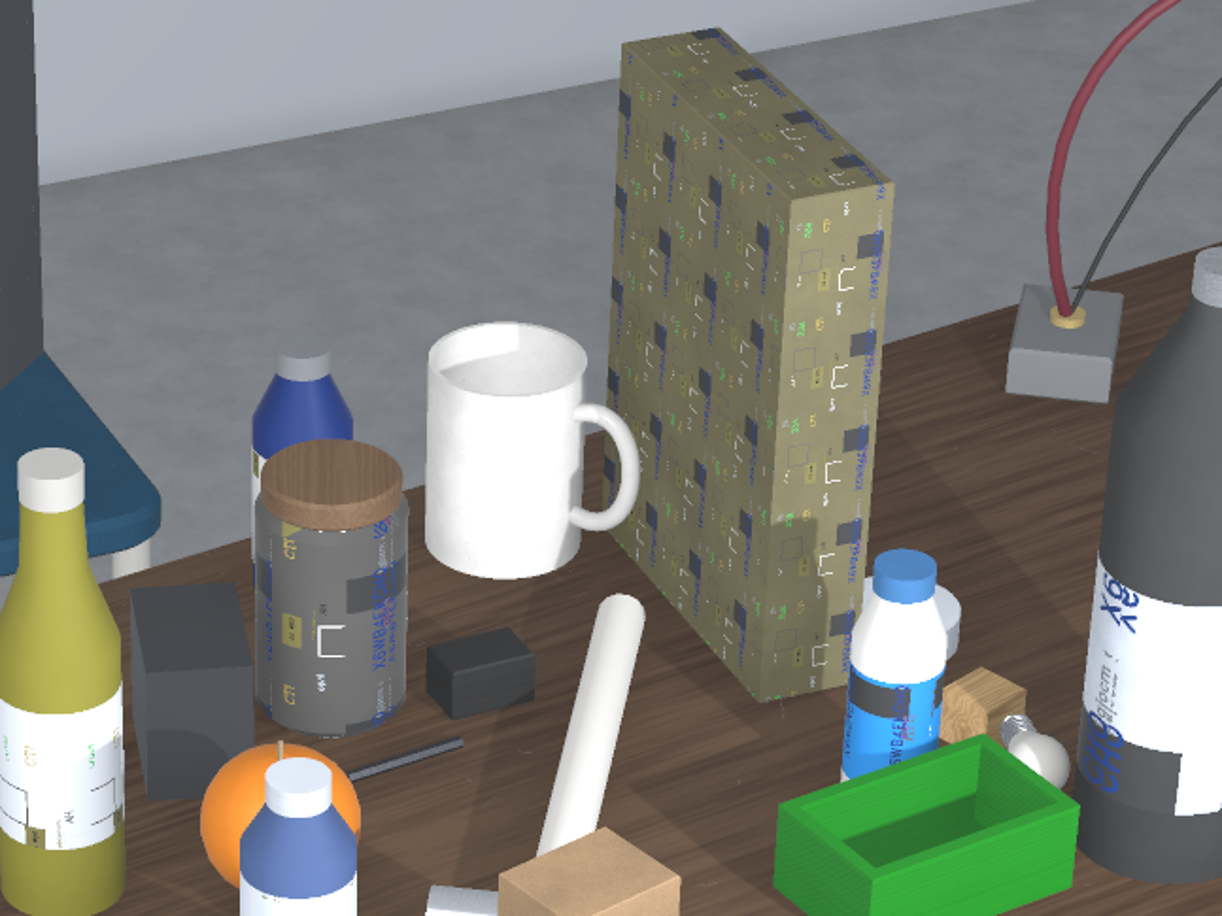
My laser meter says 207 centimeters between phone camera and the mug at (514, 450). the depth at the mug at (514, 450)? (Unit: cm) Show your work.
Depth = 207.0 cm (given)
There's nothing to calculate: the depth is 207.0 cm.
